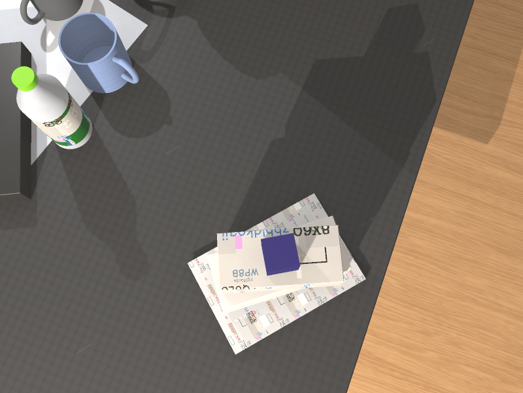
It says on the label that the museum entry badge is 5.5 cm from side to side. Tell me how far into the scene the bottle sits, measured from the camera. 76.7 cm
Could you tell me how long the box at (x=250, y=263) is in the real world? 15.5 cm
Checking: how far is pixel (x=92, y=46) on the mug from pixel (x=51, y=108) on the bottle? 20.7 cm
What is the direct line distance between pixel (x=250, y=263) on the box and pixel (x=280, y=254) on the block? 5.4 cm
